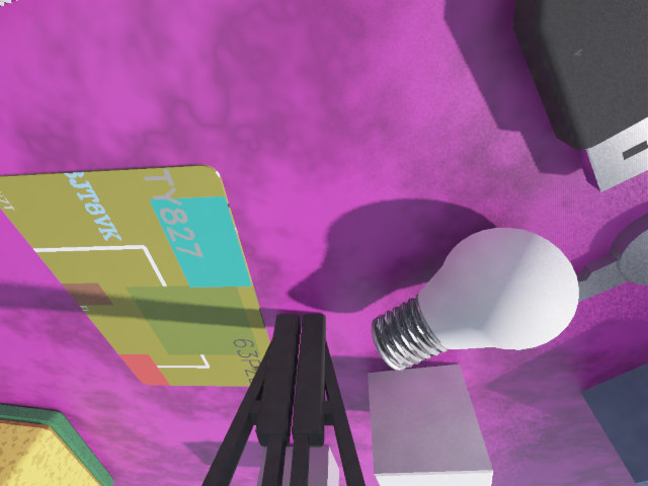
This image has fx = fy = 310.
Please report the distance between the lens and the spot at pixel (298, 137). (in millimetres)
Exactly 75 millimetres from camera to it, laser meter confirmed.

75 millimetres

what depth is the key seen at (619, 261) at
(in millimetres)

87 millimetres

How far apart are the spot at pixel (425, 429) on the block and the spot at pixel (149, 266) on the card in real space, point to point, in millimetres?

110 millimetres

